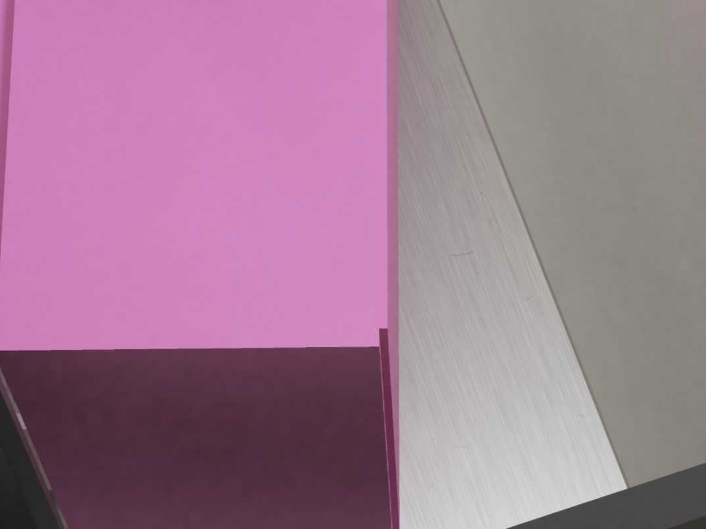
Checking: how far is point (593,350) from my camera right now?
2256 mm
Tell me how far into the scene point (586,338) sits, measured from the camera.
2269 mm
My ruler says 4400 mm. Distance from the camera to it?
4400 mm
